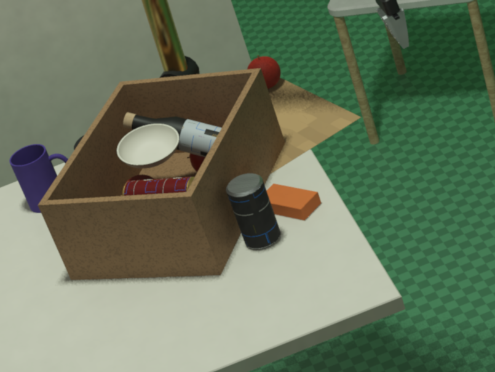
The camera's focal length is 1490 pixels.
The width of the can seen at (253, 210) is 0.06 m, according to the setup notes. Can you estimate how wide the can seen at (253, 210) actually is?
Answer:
0.06 m
